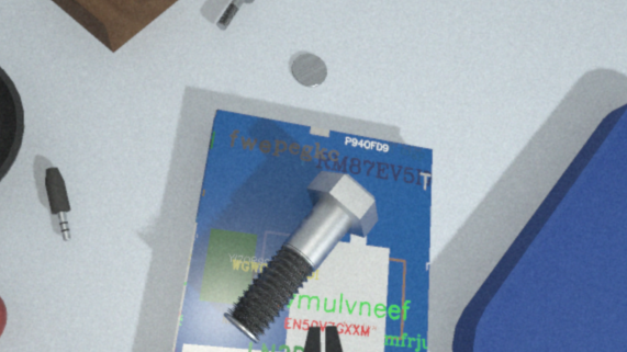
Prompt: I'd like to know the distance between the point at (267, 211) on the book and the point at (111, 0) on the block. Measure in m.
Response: 0.127

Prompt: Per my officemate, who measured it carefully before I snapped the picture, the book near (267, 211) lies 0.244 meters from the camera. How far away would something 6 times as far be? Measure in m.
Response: 1.464

